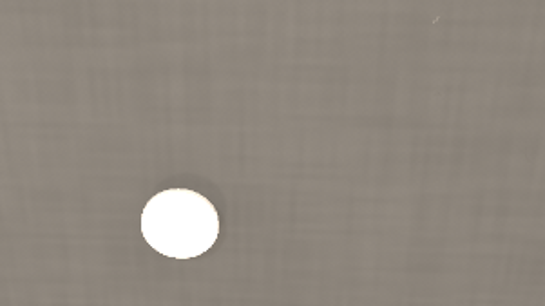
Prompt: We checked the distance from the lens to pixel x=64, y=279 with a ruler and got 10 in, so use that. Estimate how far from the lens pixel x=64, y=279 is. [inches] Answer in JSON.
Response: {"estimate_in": 10}

